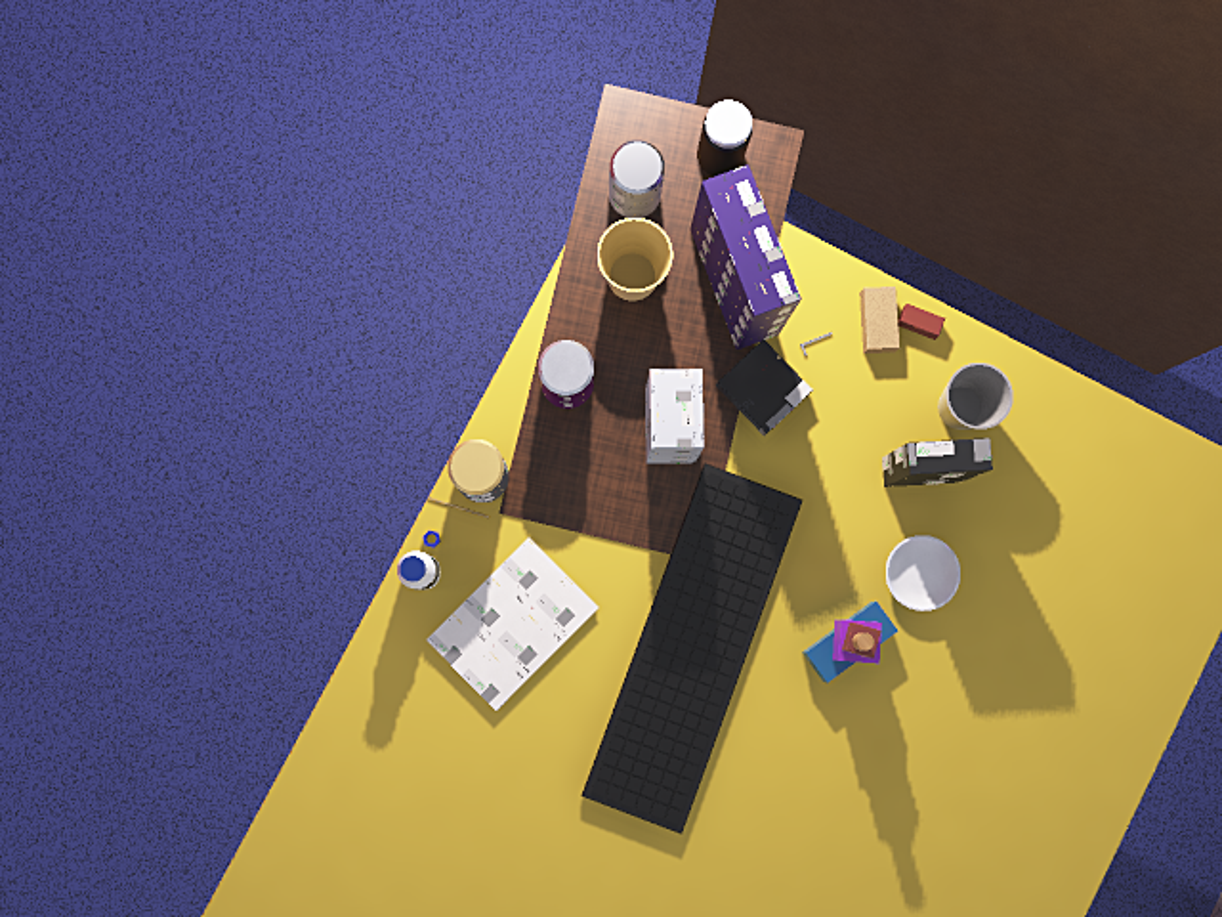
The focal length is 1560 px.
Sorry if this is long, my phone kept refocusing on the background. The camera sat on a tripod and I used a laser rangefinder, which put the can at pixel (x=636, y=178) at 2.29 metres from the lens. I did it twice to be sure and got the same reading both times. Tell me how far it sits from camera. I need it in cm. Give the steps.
Depth = 229.0 cm, as given
So the depth is 229.0 cm.
